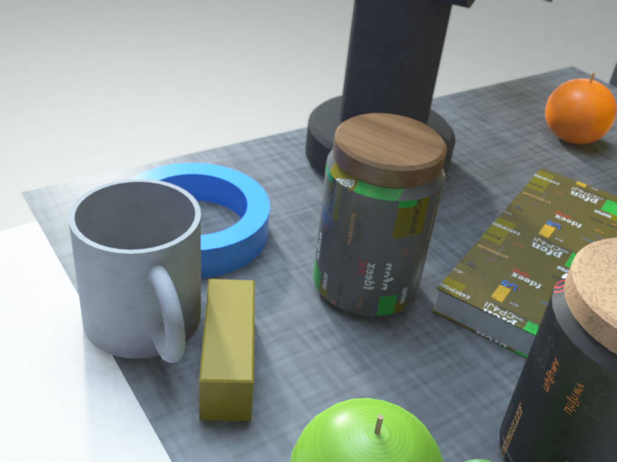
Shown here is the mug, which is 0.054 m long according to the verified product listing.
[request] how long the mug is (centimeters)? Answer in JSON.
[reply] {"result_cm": 5.4}
